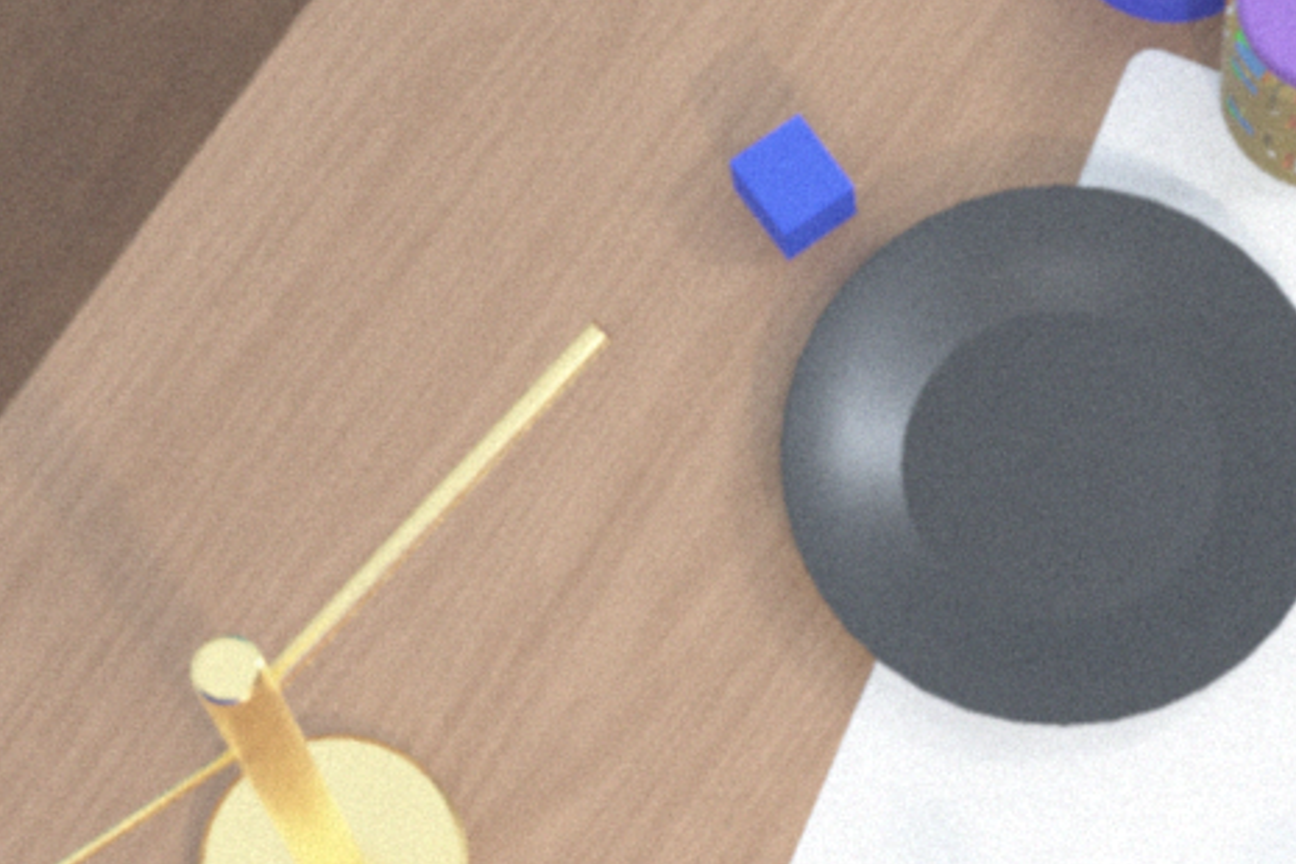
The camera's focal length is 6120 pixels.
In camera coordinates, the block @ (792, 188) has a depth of 8.3 feet.
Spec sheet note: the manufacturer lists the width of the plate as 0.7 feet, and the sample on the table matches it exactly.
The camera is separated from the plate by 7.7 feet.
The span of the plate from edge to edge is 0.7 feet.
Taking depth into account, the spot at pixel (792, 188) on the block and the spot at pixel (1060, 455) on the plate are 0.5 feet apart.
